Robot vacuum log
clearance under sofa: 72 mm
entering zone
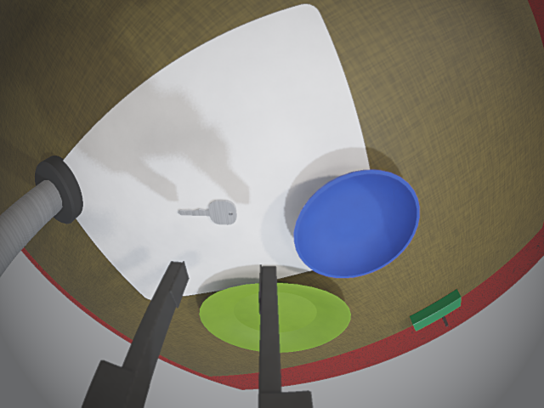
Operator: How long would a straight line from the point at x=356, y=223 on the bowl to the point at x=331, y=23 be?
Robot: Approximately 174 mm.
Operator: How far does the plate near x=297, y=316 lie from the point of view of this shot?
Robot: Approximately 286 mm.
